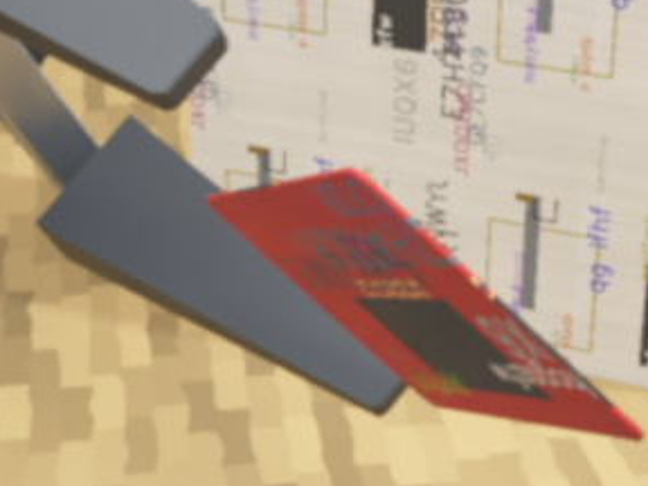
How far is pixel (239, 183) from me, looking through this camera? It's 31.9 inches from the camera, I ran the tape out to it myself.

31.9 inches

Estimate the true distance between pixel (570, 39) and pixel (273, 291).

about 10.3 inches

